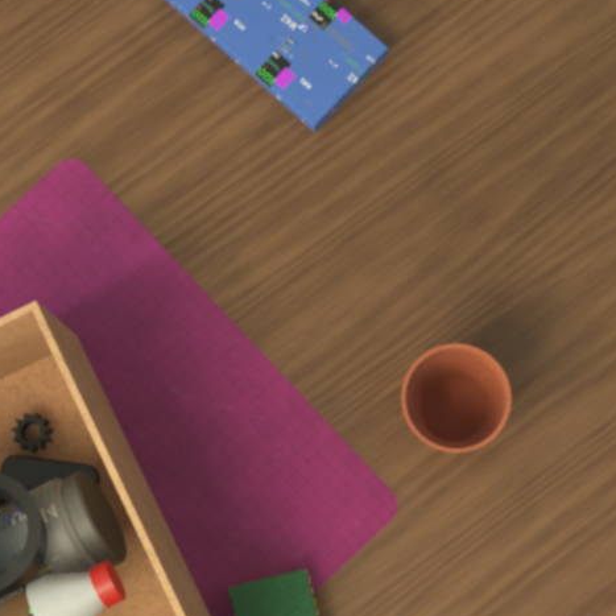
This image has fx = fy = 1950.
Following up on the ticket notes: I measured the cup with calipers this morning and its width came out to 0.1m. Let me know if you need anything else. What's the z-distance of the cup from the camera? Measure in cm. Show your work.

Actual size ~ 10.0 cm, as given
Edges: (401, 398), (511, 398)
Size in pixels = 511 - 401 = 110 px
Distance = focal length * actual size / size in pixels = 1950 * 10.0 / 110 = 177.3 cm
